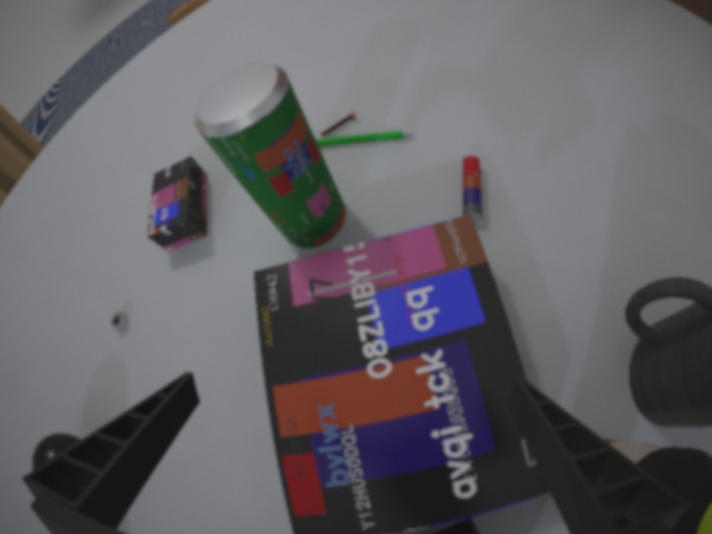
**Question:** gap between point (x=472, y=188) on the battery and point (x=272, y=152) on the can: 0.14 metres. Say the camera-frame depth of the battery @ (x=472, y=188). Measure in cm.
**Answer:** 23.4

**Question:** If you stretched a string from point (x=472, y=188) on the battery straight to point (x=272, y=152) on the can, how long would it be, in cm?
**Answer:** 14

